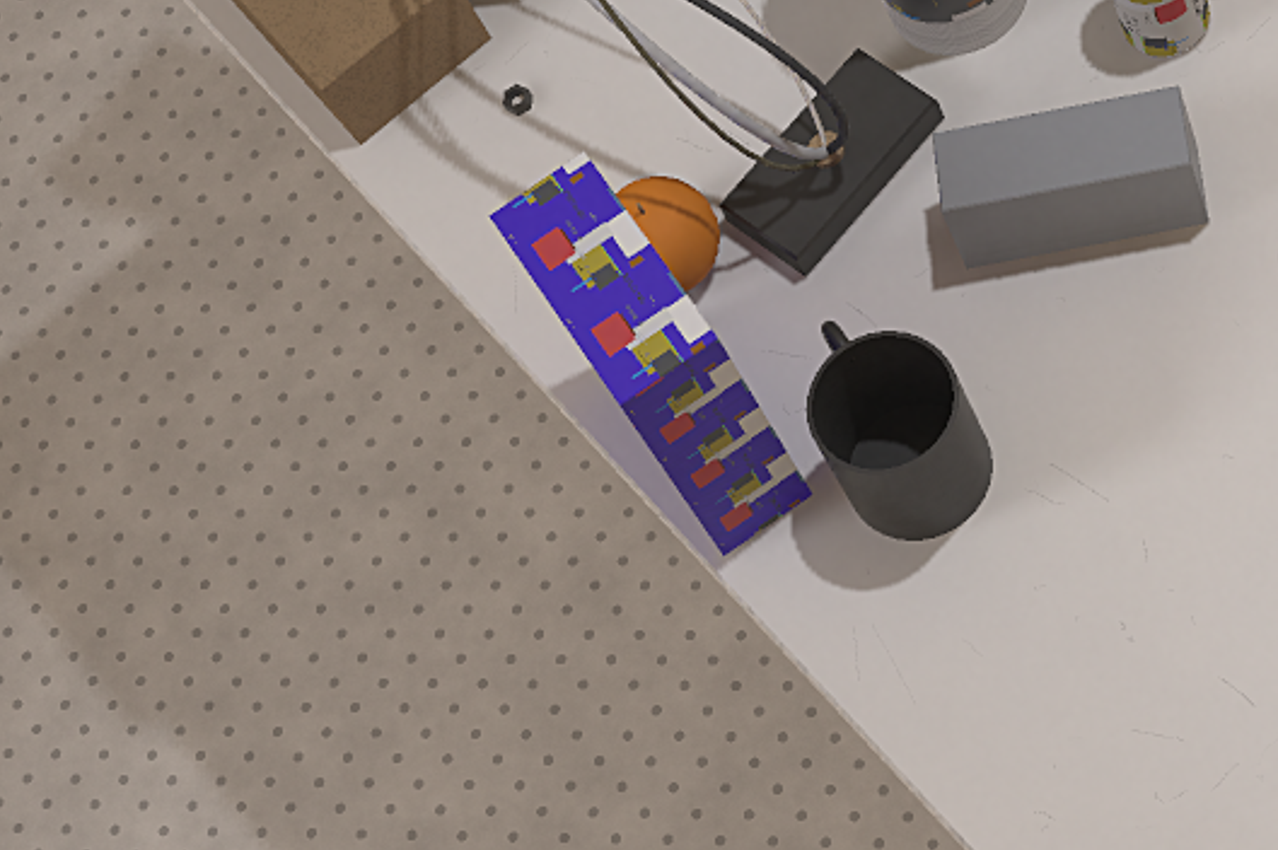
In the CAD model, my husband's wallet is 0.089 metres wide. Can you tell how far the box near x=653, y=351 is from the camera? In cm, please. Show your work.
Actual span ≈ 6.0 cm
Edge pixels: (608, 384), (703, 319)
Span in pixels = √((703 - 608)² + (384 - 319)²) = 115 px
Focal length ≈ 3710 px
Distance = focal length · actual span / span in pixels = 3710 · 6.0 / 115 = 193.6 cm
